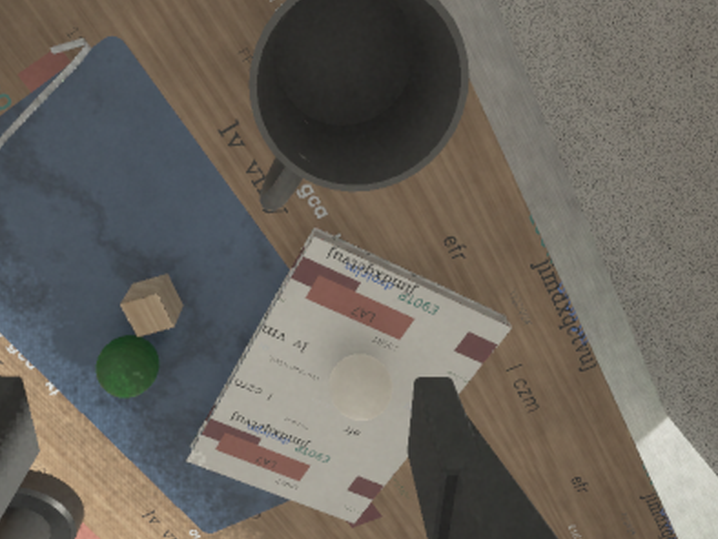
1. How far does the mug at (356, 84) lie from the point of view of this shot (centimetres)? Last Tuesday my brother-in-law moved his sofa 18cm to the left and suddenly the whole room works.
30 cm
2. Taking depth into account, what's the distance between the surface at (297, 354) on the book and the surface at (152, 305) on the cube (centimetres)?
10.7 cm
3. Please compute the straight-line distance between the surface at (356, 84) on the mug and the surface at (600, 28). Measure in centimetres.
48.7 cm
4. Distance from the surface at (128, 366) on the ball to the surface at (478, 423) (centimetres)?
26.9 cm
